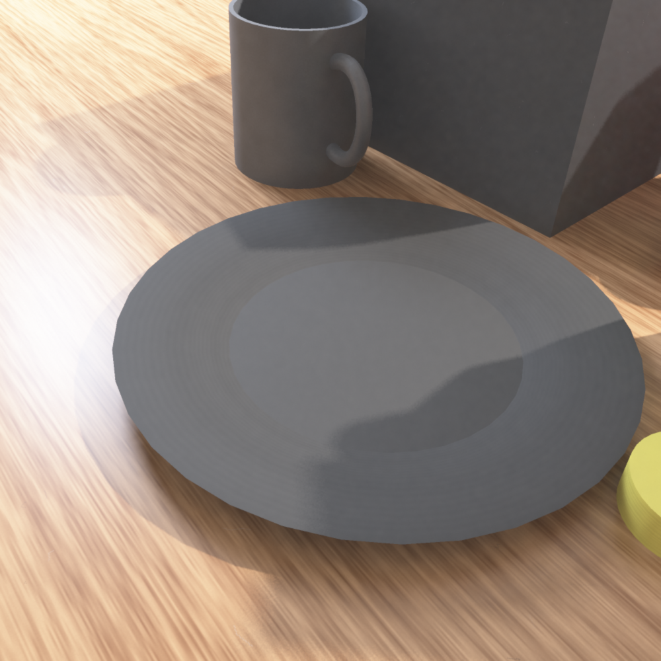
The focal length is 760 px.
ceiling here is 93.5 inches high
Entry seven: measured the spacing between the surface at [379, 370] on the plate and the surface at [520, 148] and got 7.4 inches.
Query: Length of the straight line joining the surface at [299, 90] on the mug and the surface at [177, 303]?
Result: I get 6.5 inches.
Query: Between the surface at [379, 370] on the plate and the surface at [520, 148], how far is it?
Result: I get 7.4 inches.
